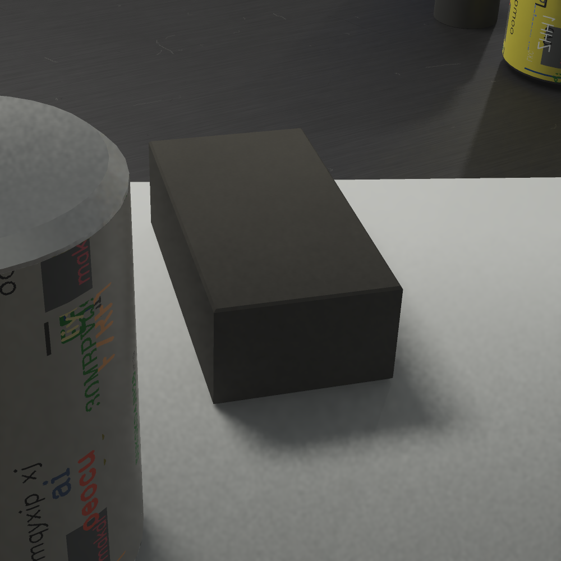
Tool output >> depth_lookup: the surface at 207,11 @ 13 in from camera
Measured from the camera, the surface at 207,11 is 13 in away.
